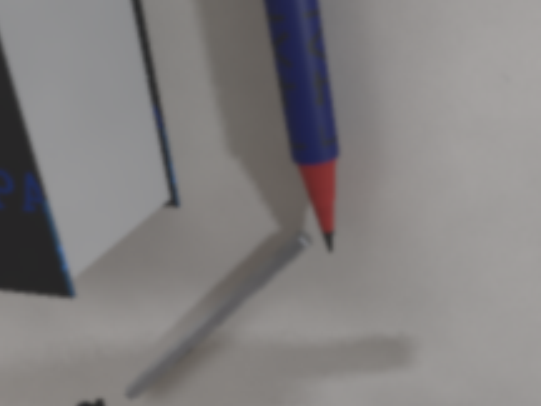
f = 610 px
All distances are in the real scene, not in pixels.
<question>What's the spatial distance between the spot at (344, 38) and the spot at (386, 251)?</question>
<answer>0.044 m</answer>
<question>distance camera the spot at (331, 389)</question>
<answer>0.148 m</answer>
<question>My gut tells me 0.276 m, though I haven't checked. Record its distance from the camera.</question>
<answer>0.148 m</answer>
